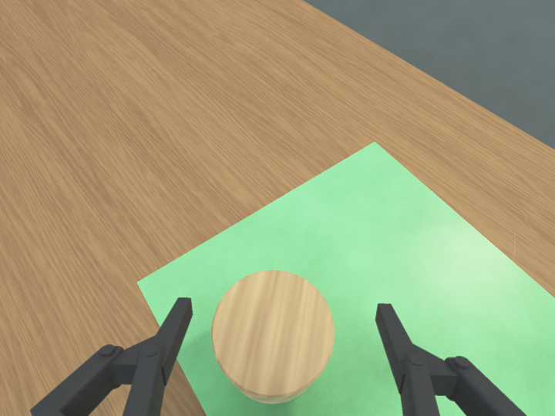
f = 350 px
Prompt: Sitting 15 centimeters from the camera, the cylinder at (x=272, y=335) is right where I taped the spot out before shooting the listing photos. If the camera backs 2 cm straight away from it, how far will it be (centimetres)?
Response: That would be 17 cm.

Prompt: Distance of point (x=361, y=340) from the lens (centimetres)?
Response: 19.4 cm from the camera.

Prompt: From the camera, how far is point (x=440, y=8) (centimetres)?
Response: That's 51.1 cm.

